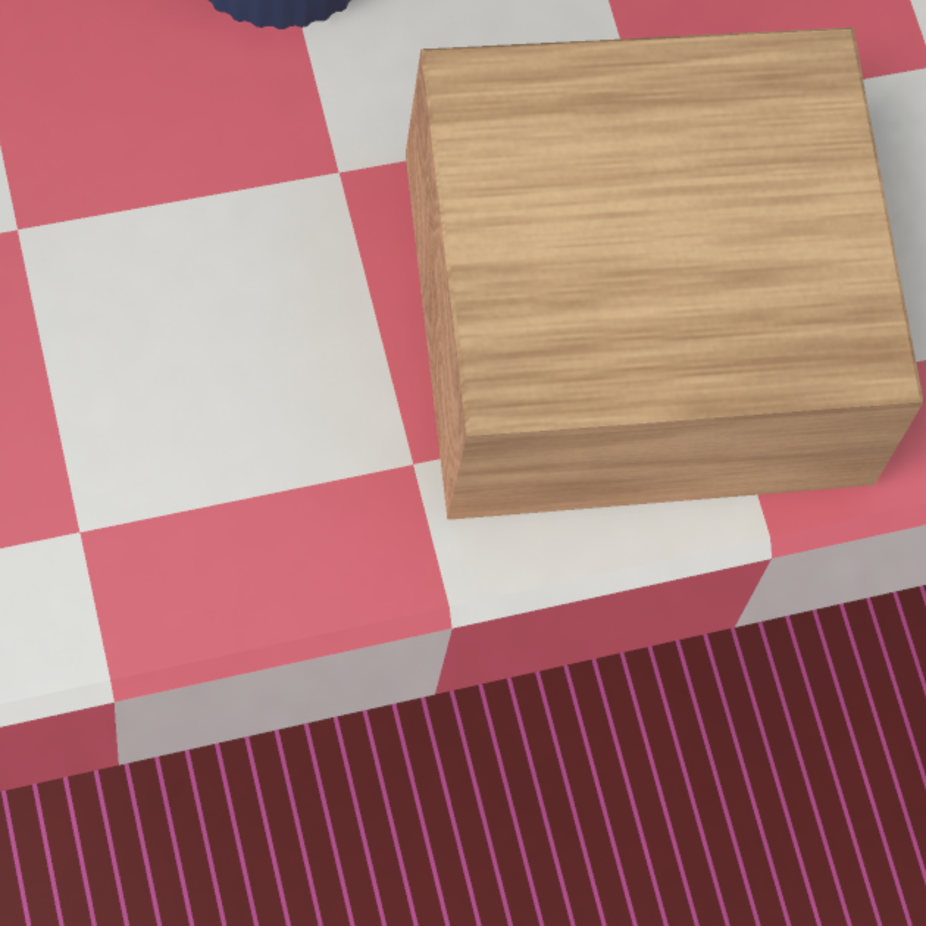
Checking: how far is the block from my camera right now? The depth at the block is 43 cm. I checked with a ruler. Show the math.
Distance from the camera: about 43.0 cm (as stated)
No estimate is needed, so the answer is 43.0 cm.
